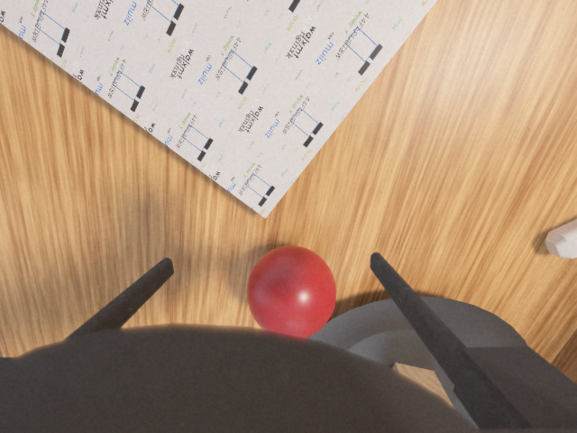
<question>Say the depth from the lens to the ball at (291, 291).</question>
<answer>14.4 centimetres</answer>
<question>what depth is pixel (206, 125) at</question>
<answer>15.5 centimetres</answer>
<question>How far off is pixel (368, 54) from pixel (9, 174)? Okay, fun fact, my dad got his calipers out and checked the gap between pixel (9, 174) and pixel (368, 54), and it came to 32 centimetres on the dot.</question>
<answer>32 centimetres</answer>
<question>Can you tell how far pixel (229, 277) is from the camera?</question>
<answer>23.3 centimetres</answer>
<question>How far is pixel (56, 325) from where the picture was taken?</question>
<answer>27 centimetres</answer>
